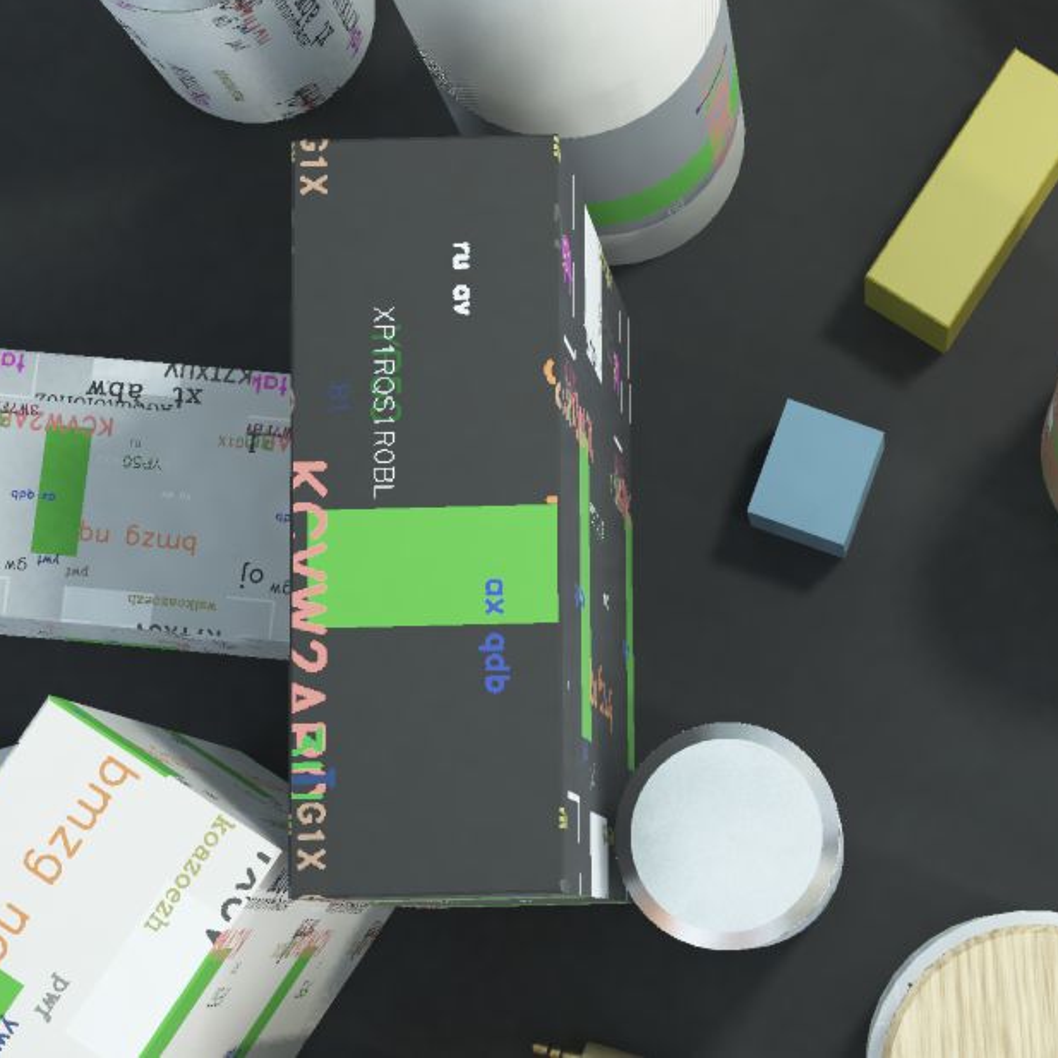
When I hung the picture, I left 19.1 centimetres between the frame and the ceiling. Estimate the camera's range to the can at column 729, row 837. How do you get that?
Physical span ≈ 5.3 cm
Opposite edges: (616, 835), (842, 835)
Span in pixels = 842 − 616 = 226 px
Focal length ≈ 3280 px
Depth = focal length × physical span / span in pixels = 3280 × 5.3 / 226 = 76.9 cm
